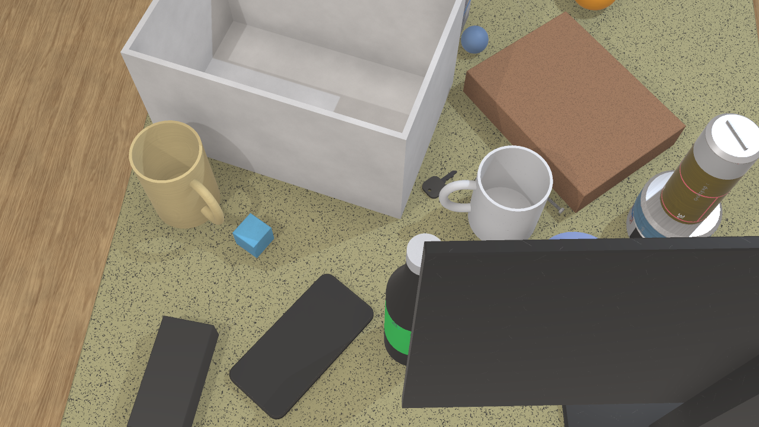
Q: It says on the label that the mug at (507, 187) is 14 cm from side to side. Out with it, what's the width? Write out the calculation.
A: True size ≈ 14.0 cm, as given
No estimate is needed, so the answer is 14.0 cm.
